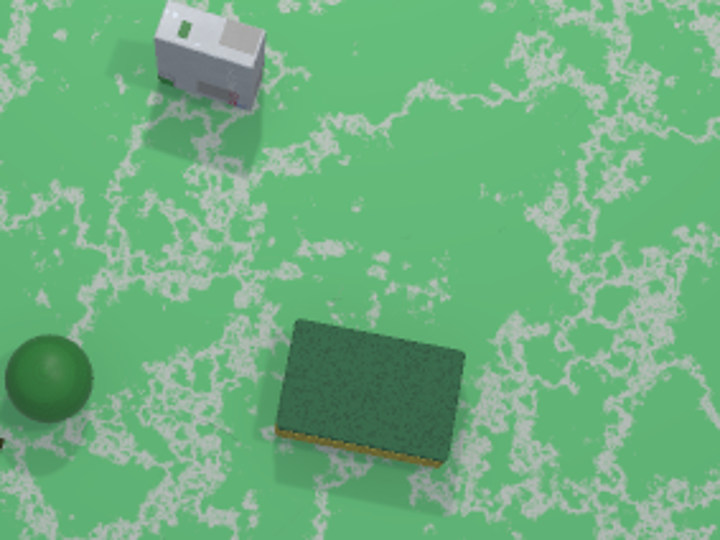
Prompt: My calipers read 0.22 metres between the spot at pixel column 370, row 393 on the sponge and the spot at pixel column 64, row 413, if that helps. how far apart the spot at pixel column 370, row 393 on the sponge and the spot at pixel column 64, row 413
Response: 0.22 metres

